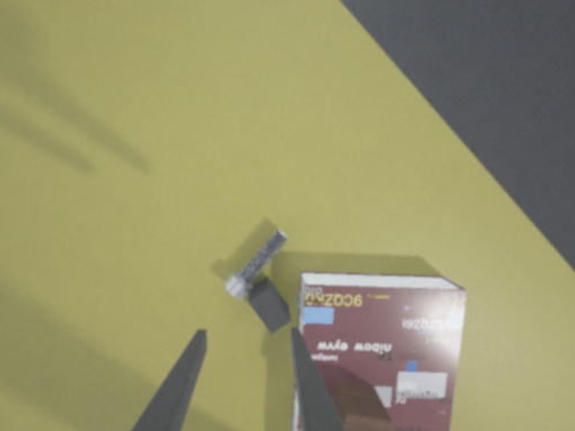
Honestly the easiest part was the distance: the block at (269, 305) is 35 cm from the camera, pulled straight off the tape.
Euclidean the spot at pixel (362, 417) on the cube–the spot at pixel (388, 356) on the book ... 7.9 cm
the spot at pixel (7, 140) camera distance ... 33.3 cm
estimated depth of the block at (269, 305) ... 35 cm
